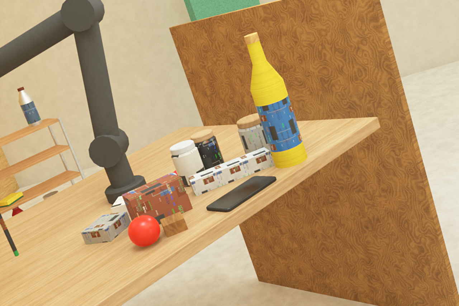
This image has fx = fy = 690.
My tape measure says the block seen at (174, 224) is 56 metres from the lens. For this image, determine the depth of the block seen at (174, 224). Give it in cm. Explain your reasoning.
56 metres can't be right, so I'll go by the picture.
Real span ≈ 4.5 cm
Edges: (163, 228), (184, 220)
Span in pixels = sqrt((184 - 163)^2 + (228 - 220)^2) = 22 px
Depth = focal length * real span / span in pixels = 690 * 4.5 / 22 = 141.1 cm
